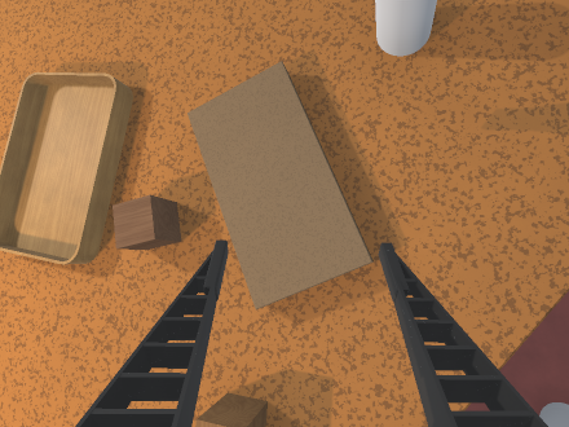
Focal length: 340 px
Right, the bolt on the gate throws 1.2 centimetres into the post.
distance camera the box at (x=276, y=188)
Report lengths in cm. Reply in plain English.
It's roughly 28.7 centimetres from the lens.
